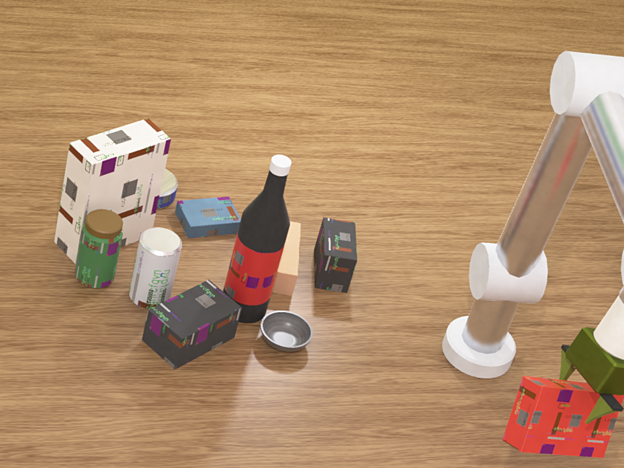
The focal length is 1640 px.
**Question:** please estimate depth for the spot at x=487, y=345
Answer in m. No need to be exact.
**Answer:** 2.6 metres

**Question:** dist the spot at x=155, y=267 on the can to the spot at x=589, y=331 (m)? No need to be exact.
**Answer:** 0.7 metres

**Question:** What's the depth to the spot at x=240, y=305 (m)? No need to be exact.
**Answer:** 2.6 metres

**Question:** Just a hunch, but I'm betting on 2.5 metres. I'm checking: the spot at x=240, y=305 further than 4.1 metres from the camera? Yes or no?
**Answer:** no

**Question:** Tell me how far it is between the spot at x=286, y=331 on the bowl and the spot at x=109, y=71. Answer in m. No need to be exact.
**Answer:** 0.7 metres

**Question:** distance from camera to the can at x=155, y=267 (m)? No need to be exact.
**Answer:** 2.5 metres

